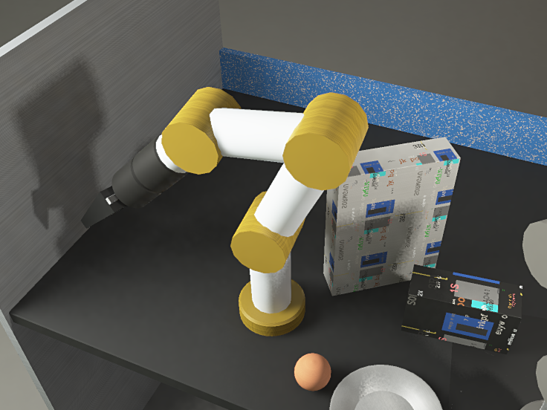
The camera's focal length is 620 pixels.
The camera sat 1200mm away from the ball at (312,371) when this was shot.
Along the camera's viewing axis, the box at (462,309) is 1242mm out.
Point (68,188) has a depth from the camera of 1498mm.
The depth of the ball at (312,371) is 1200mm.
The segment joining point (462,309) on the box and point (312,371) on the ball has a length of 330mm.
